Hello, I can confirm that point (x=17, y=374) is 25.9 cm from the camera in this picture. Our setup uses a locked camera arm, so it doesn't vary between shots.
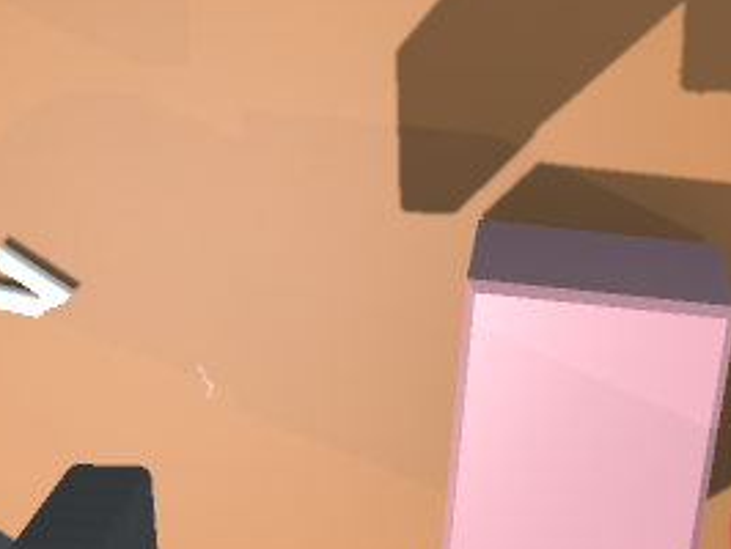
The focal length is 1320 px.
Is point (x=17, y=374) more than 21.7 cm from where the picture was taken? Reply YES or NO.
YES
